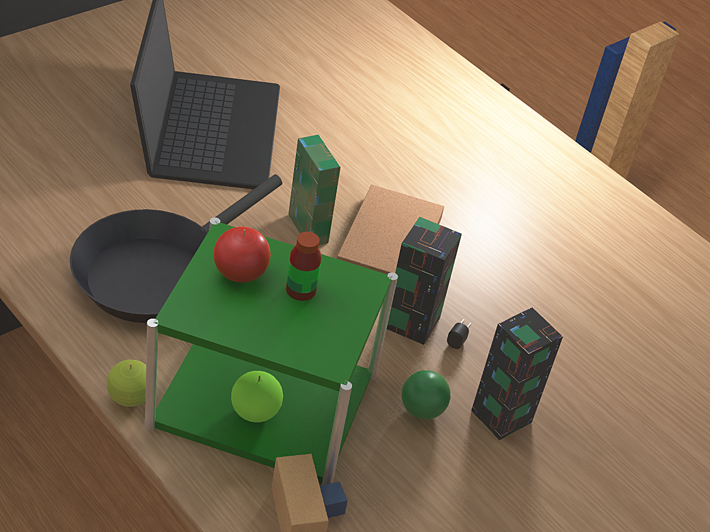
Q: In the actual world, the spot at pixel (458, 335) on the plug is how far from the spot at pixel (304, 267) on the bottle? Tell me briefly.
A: About 1.3 feet, straight-line.
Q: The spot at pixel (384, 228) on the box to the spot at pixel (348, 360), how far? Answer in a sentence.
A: I'd say 1.7 feet.
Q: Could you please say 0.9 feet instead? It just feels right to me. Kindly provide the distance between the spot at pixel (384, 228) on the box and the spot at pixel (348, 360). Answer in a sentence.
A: I get 1.7 feet.
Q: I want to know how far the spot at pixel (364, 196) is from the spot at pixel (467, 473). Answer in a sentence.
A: It comes to 2 feet.
